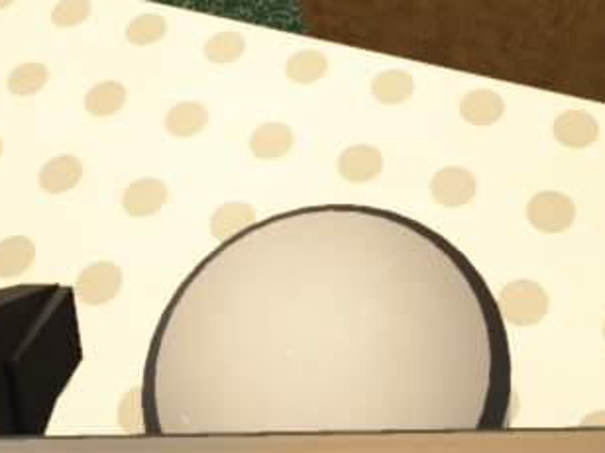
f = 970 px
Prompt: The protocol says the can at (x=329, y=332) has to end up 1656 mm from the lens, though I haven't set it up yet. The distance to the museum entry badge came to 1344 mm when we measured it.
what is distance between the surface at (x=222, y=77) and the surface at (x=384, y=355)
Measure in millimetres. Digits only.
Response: 202

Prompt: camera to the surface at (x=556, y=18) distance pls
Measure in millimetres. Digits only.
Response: 721

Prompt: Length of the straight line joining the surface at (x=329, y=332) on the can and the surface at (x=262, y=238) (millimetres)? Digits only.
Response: 26

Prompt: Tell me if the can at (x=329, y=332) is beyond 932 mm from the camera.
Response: No.

